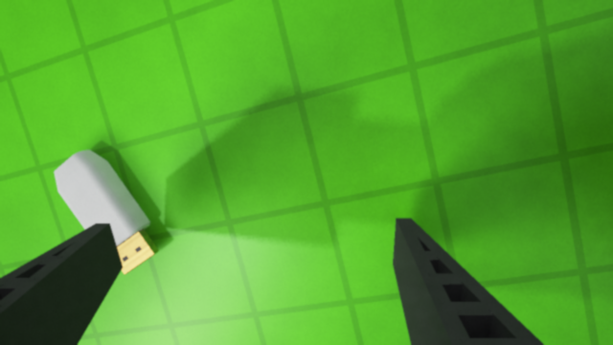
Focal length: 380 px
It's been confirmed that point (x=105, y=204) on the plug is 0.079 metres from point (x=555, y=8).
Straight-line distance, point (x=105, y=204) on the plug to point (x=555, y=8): 0.079 metres.
